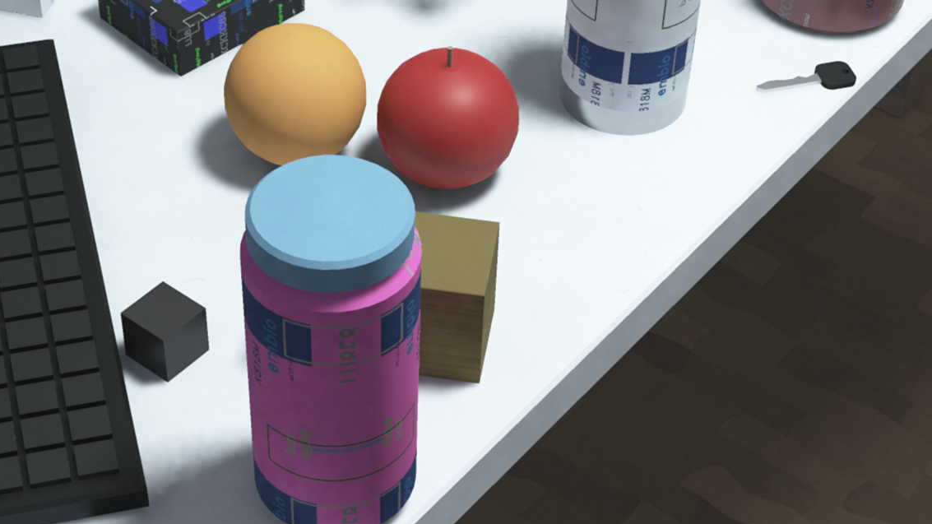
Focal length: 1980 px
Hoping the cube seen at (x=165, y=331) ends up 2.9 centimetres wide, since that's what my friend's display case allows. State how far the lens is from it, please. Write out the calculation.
True size: about 3.9 cm
Endpoints: (130, 358), (199, 304)
Size in the image = sqrt((199 - 130)^2 + (358 - 304)^2) = 88 px
Distance from the camera = focal length * true size / size in the image = 1980 * 3.9 / 88 = 87.8 cm
